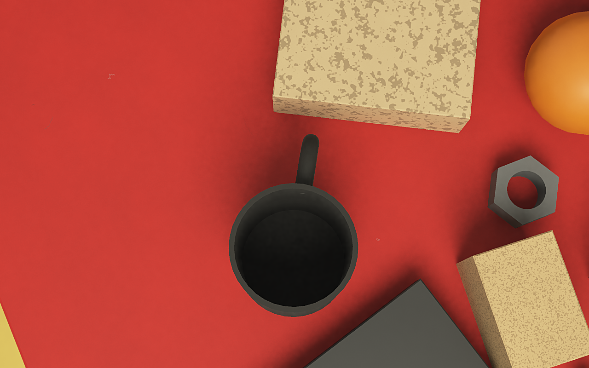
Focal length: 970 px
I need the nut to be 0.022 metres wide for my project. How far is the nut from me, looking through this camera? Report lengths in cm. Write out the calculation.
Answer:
True size ≈ 4.7 cm
Edge pixels: (488, 205), (558, 177)
Apparent size = √((558 - 488)² + (205 - 177)²) = 75 px
Depth = focal length × true size / apparent size = 970 × 4.7 / 75 = 60.8 cm
